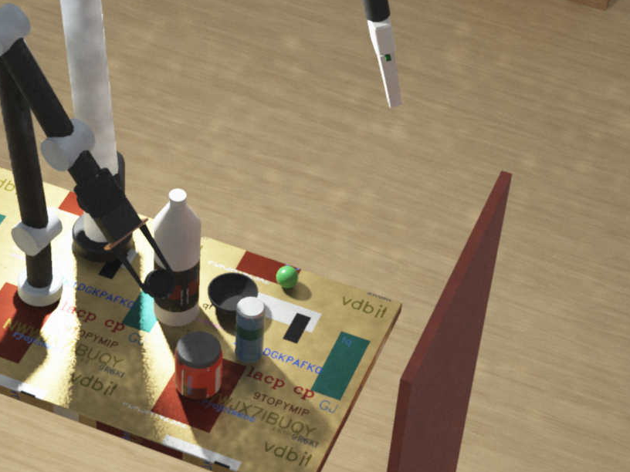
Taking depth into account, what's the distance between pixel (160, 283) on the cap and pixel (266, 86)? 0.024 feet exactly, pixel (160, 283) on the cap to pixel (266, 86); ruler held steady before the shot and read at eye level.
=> Roughly 6.9 feet. The 0.024 feet figure must have the wrong number or unit.
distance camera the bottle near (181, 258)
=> 11.7 feet
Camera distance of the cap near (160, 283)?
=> 11.4 feet
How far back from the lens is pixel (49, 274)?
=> 12.1 feet
